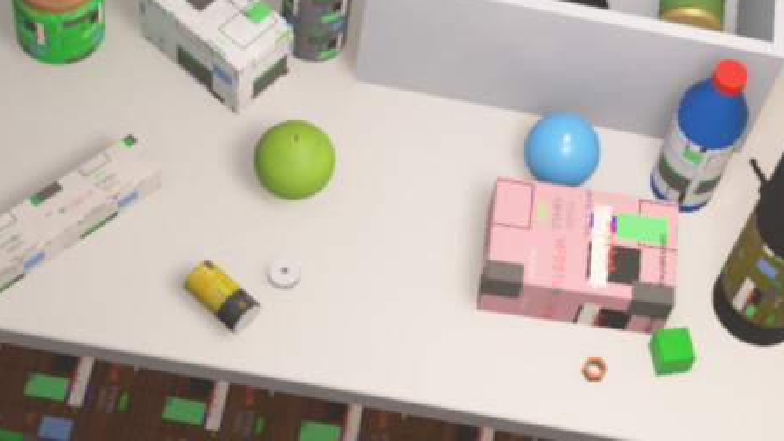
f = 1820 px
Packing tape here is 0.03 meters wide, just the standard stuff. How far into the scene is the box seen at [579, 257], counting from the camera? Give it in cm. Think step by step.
Actual span ~ 11.9 cm
Opposite edges: (571, 323), (590, 190)
Span in the image = sqrt((590 - 571)**2 + (323 - 190)**2) = 134 px
Depth = focal length * actual span / span in the image = 1820 * 11.9 / 134 = 161.6 cm
